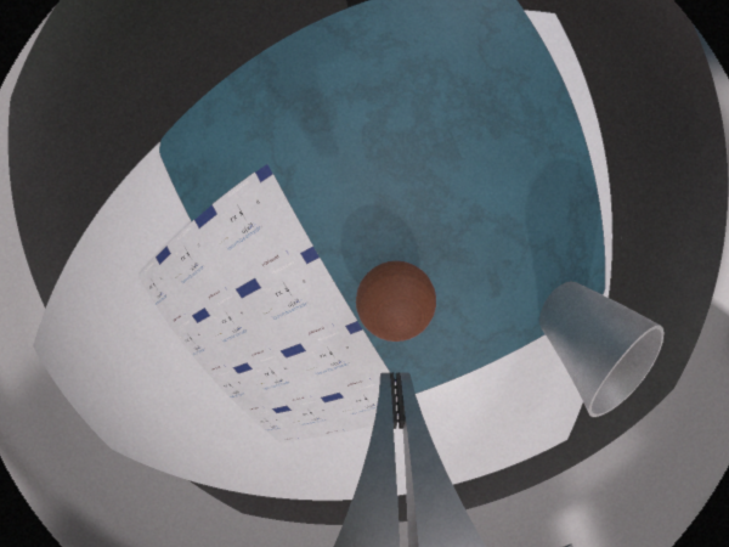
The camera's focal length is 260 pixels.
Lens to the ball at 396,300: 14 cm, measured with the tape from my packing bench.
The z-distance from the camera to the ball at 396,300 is 14 cm.
